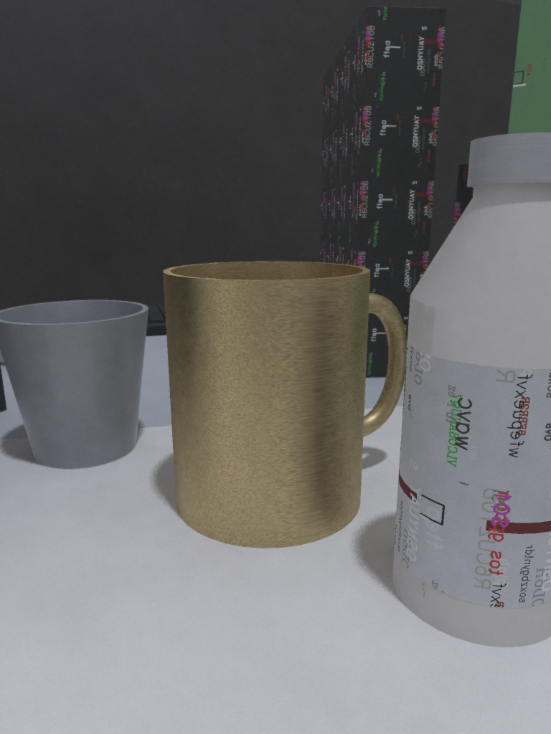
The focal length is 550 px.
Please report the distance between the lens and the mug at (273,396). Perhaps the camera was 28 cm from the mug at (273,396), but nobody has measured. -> 21.1 cm
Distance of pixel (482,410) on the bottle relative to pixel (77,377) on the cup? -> 20.3 cm
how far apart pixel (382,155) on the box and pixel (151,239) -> 64.7 cm
